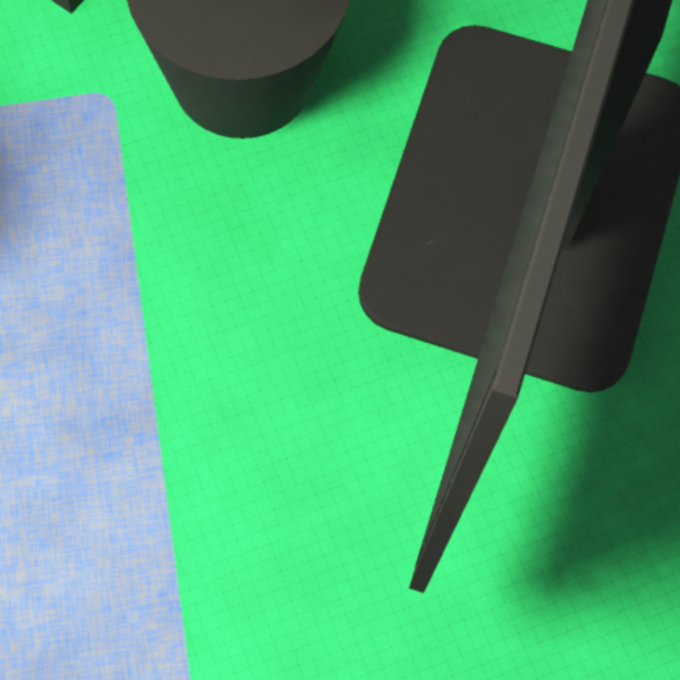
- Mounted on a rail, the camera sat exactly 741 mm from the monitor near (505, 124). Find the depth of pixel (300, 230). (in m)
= 0.729
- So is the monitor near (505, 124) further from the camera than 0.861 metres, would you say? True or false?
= false
